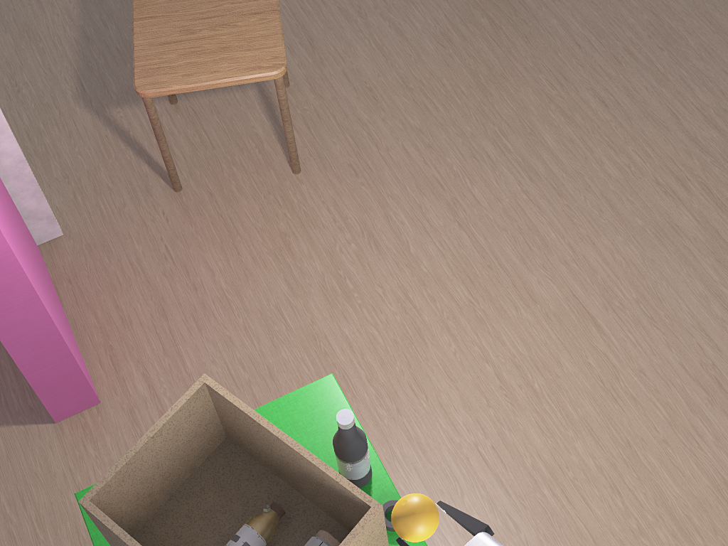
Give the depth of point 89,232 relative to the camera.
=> 3.43 m
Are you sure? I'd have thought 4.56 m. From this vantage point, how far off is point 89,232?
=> 3.43 m
